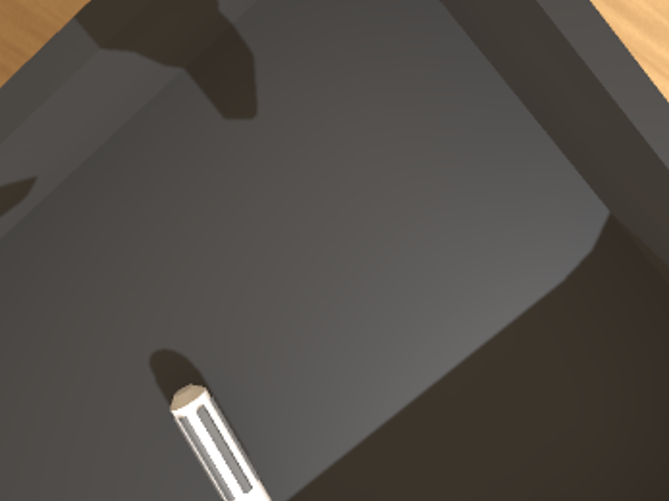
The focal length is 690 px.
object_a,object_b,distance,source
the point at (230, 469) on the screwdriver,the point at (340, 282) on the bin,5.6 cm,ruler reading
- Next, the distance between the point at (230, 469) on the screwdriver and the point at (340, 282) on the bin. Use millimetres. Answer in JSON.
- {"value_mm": 56}
